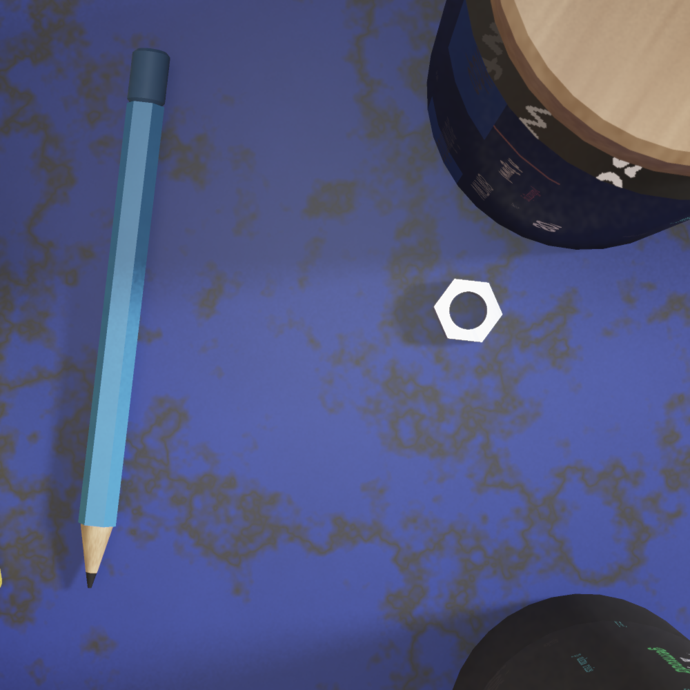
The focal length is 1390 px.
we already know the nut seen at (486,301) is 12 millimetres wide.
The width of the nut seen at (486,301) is 12 millimetres.
